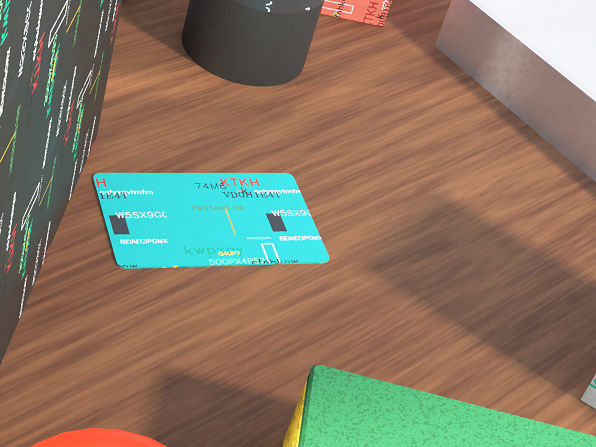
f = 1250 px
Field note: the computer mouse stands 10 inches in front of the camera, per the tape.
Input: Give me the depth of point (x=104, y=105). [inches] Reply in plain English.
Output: The z-distance from the camera to point (x=104, y=105) is 21.1 inches.
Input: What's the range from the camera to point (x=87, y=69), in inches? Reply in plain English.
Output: Relative to the camera, point (x=87, y=69) sits at a depth of 17 inches.
